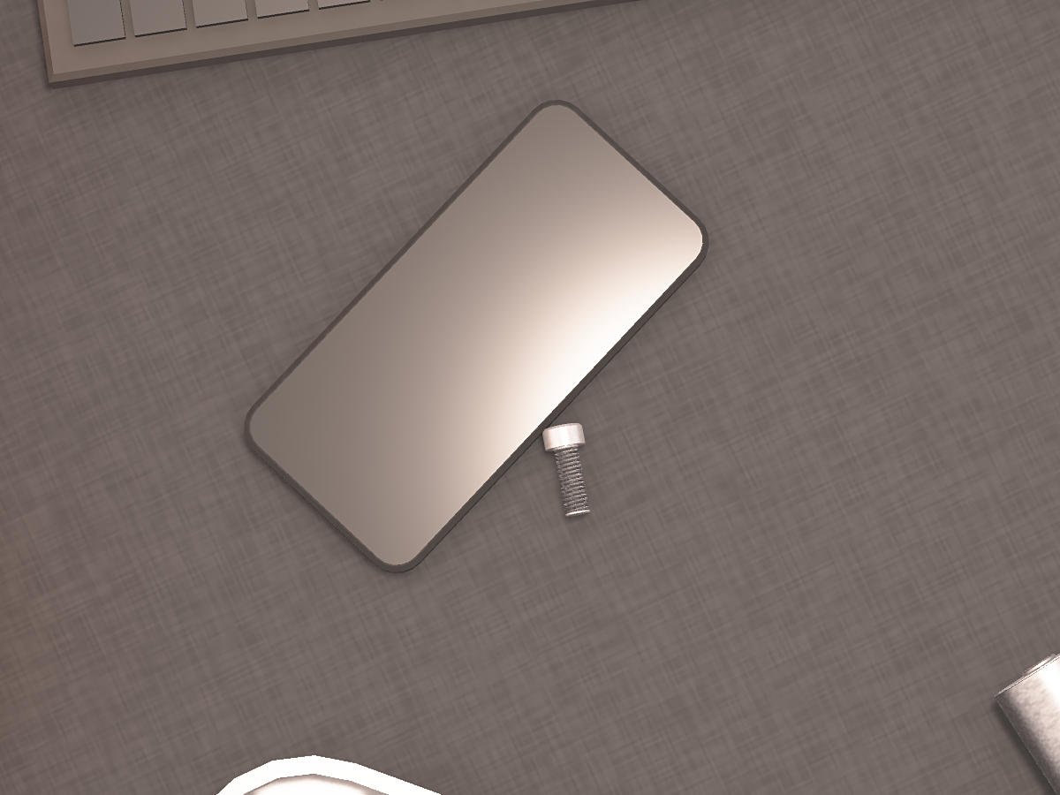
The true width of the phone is 7 cm.
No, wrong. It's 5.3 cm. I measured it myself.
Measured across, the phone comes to 5.3 cm.
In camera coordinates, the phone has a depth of 90.1 cm.
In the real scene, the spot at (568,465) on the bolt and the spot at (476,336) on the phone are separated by 3.7 cm, point to point.
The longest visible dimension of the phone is 10.9 cm.
